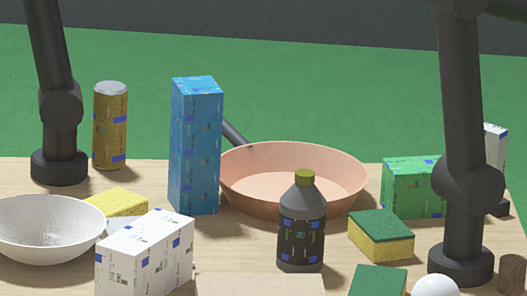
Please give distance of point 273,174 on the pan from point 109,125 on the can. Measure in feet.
0.9 feet.

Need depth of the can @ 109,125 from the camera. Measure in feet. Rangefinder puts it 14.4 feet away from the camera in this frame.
14.4 feet.

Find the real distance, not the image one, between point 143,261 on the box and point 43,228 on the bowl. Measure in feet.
0.9 feet.

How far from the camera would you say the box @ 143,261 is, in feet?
13 feet.

